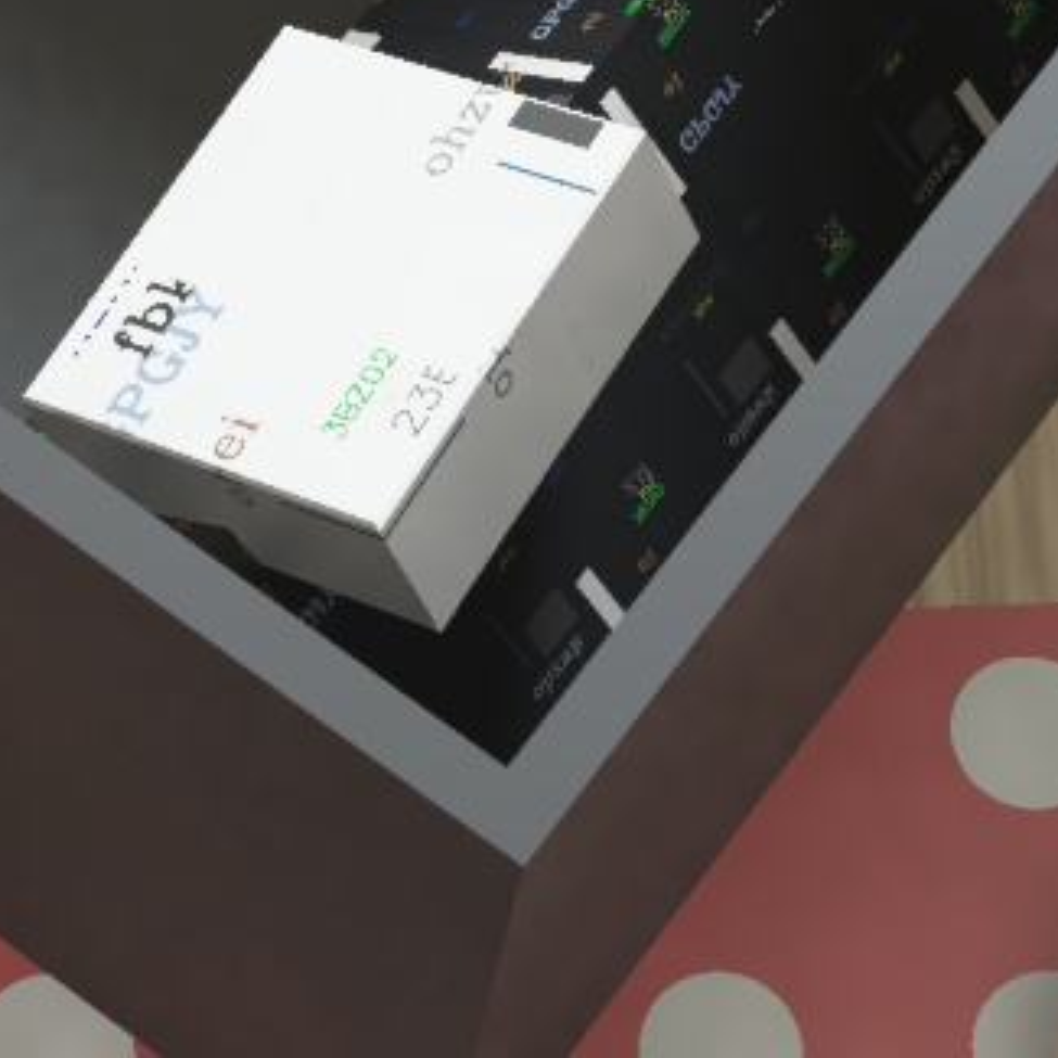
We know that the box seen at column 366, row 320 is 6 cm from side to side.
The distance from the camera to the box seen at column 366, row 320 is 63 cm.
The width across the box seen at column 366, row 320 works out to 6 cm.
